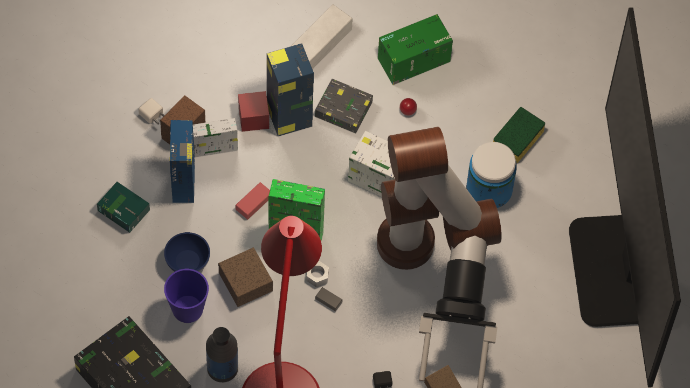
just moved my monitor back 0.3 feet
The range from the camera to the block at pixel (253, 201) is 15.2 feet.
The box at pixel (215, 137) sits 15.3 feet from the camera.
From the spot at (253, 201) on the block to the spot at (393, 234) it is 0.9 feet.
